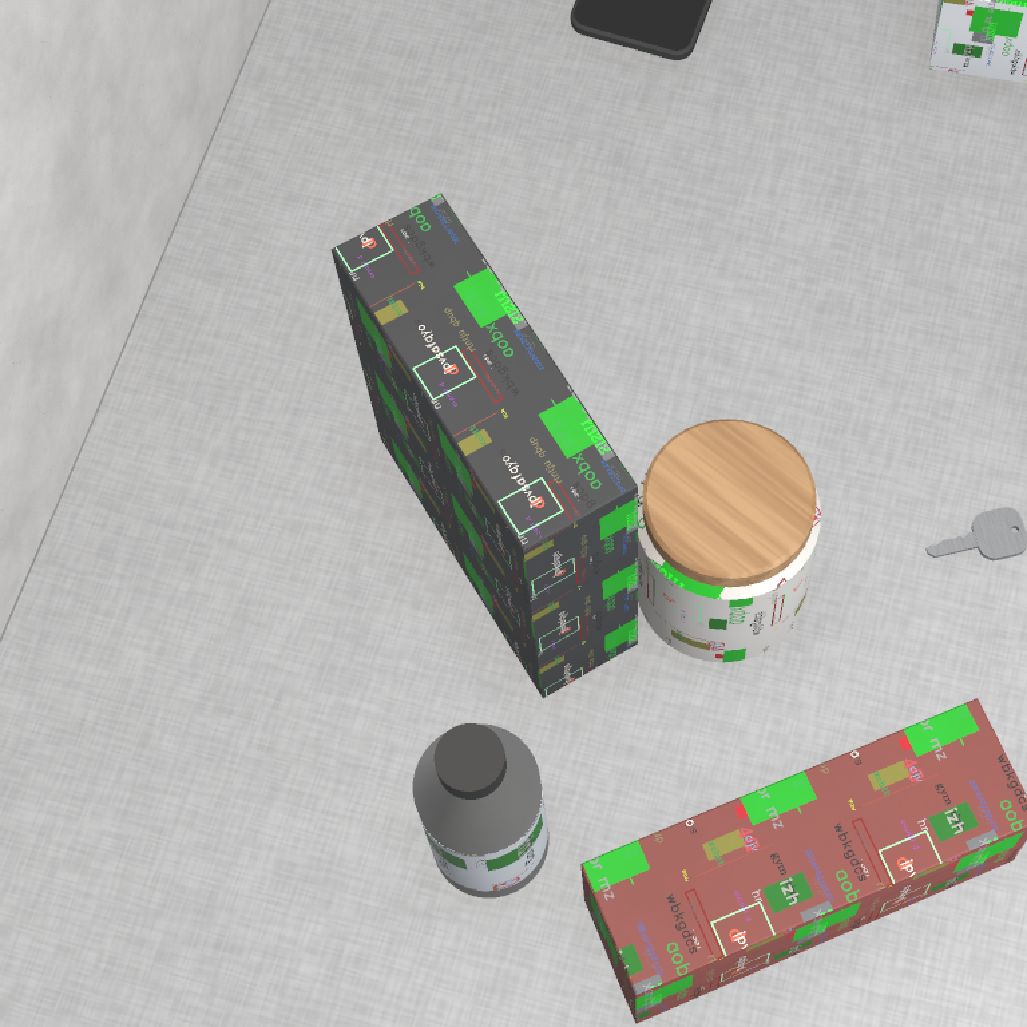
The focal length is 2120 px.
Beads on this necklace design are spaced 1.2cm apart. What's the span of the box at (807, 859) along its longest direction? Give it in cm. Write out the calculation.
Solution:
Depth ≈ 95.3 cm
Edges: (603, 945), (1013, 770)
Apparent size = √((1013 - 603)² + (945 - 770)²) = 446 px
Actual size = depth × apparent size / focal length = 95.3 × 446 / 2120 = 20.0 cm
